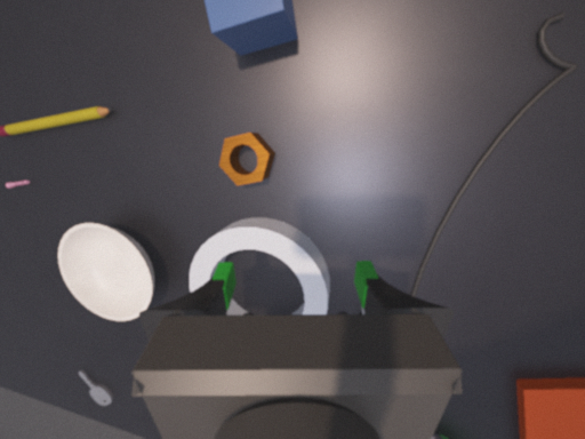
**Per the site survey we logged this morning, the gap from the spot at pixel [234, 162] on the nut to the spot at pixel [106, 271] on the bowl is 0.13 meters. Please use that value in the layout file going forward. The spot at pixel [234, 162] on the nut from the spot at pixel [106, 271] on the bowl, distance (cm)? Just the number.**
13

